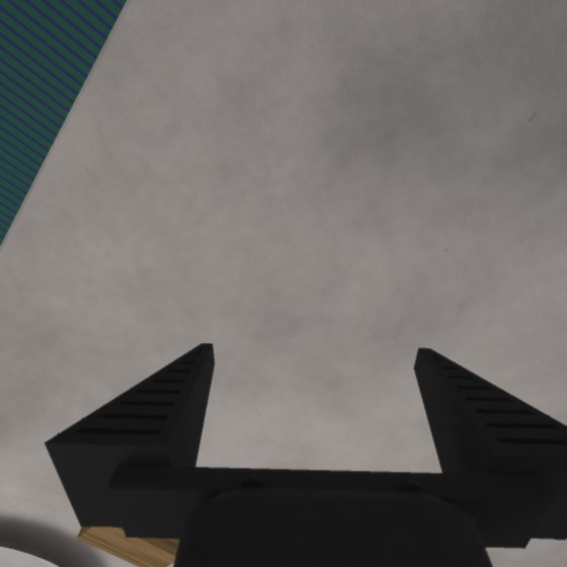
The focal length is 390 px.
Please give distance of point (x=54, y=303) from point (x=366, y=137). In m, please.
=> 0.187 m
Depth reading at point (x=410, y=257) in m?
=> 0.197 m
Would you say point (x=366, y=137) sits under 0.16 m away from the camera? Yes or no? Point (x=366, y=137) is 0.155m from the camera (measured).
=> Yes
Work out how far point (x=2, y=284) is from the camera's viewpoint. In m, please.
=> 0.193 m
